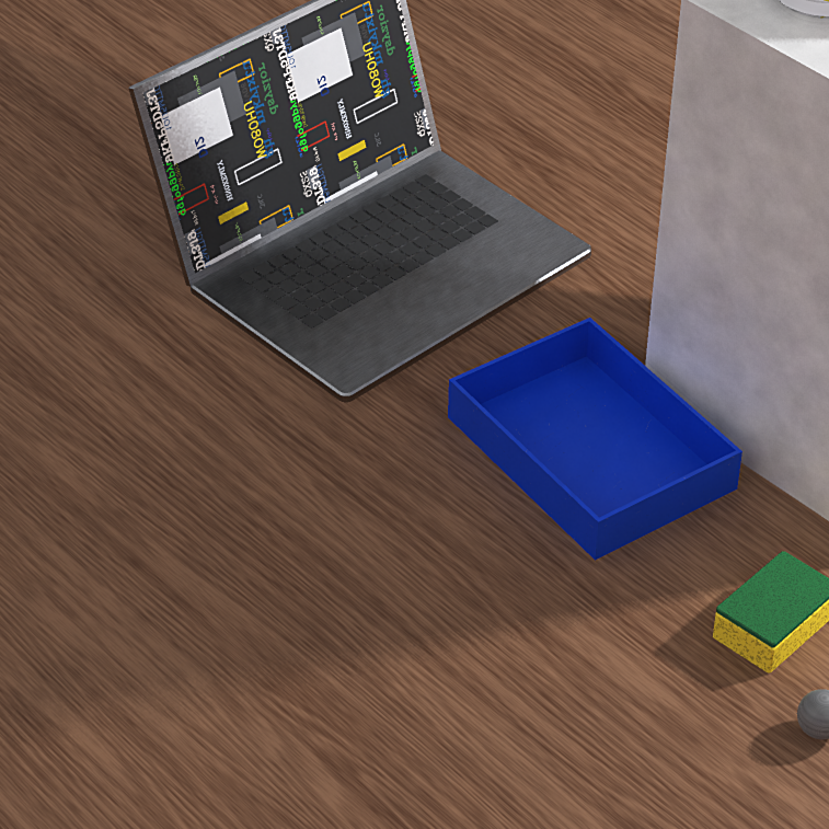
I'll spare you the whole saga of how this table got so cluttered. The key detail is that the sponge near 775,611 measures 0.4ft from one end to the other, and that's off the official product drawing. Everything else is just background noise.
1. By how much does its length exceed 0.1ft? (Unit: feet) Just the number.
0.3
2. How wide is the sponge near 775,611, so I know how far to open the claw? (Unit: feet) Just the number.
0.3
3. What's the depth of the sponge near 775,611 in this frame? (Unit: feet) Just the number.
8.2
